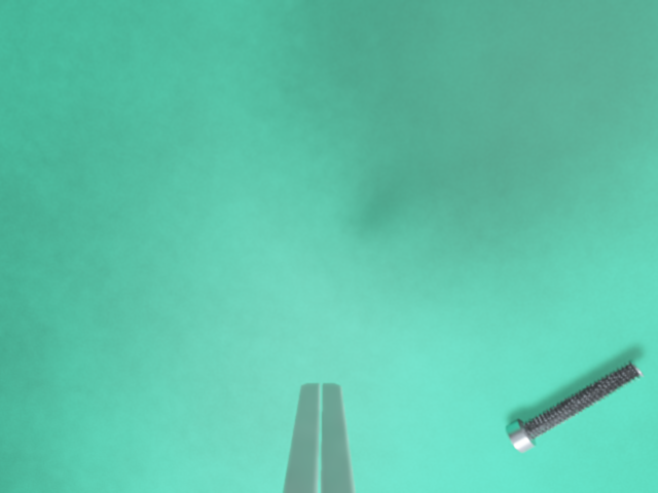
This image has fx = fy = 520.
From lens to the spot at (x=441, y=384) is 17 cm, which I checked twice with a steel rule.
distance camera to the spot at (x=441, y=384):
17 cm
